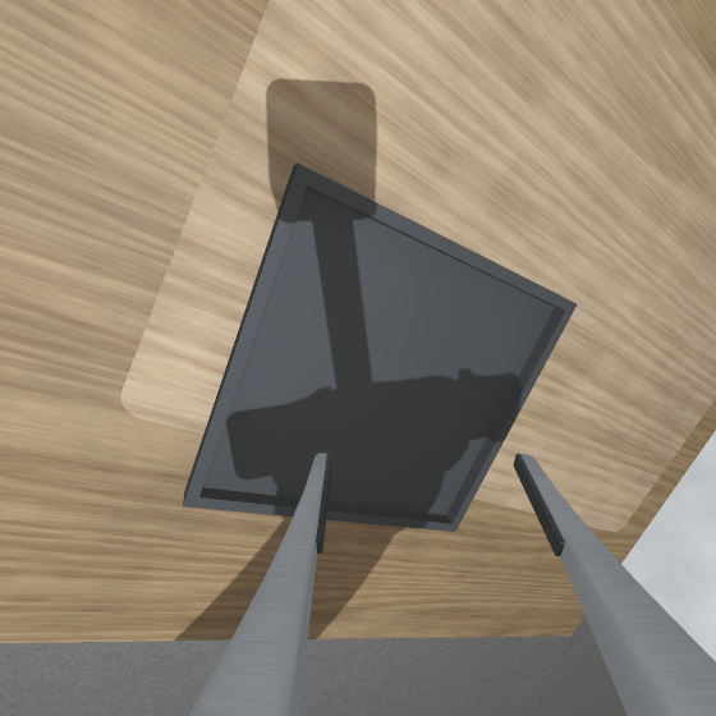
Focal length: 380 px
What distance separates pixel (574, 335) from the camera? 26.5 centimetres
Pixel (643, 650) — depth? 8.5 centimetres
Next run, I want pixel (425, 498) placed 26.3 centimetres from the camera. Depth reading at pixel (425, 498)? 26.9 centimetres
